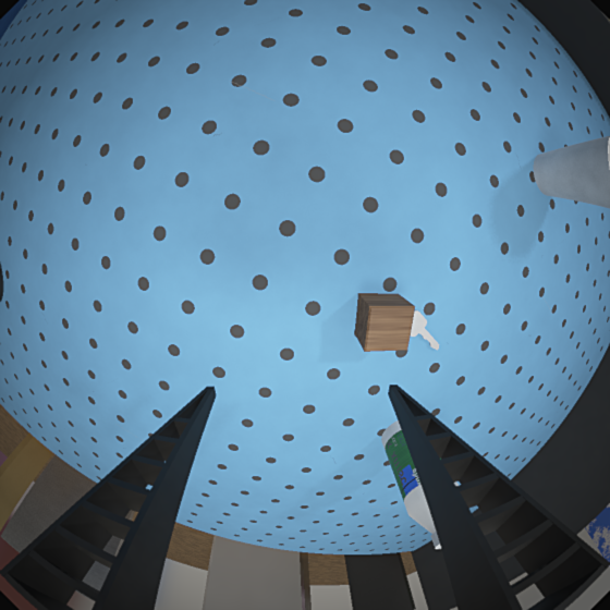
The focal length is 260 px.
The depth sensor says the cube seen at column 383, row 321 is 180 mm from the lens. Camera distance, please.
180 mm.
